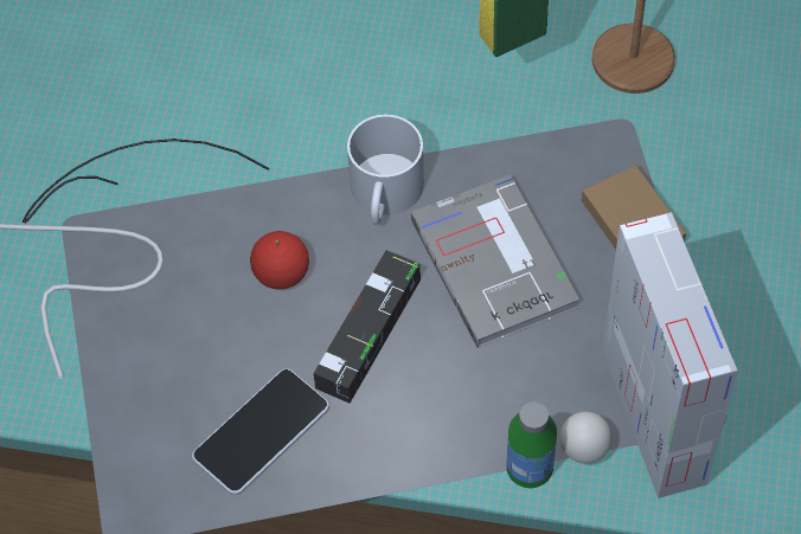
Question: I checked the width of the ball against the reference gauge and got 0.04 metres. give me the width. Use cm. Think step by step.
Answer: Physical size ≈ 4.0 cm, as given
Answer: 4.0 cm
